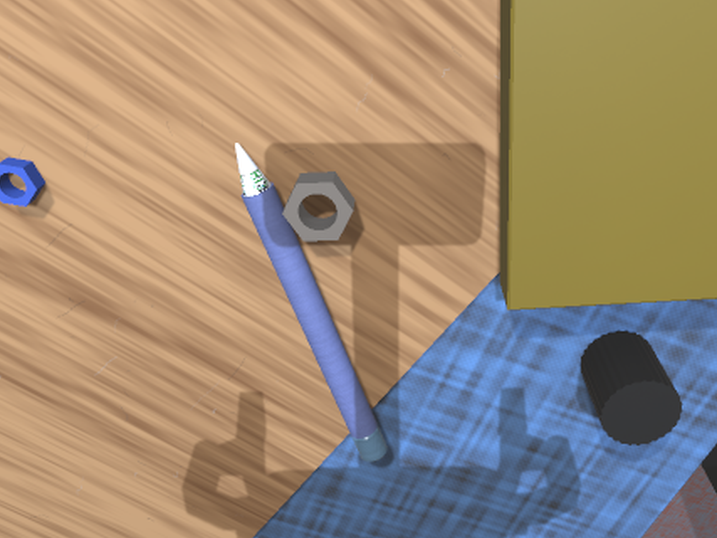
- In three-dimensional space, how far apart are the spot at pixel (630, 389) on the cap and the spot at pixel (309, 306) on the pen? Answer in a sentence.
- It's about 109 millimetres.
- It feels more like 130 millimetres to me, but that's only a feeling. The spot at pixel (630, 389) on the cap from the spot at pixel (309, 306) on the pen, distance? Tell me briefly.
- About 109 millimetres apart.
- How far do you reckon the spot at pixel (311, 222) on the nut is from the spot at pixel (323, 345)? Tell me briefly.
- Approximately 44 millimetres.
